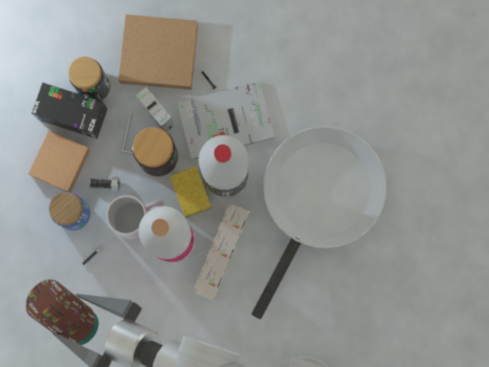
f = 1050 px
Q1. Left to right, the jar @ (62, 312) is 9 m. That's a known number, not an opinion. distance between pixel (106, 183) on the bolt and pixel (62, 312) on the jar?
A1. ~0.4 m

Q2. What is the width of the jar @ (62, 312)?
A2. That 9 m doesn't fit this picture. I'd estimate 0.07 m.

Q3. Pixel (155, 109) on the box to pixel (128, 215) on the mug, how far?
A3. ~0.22 m

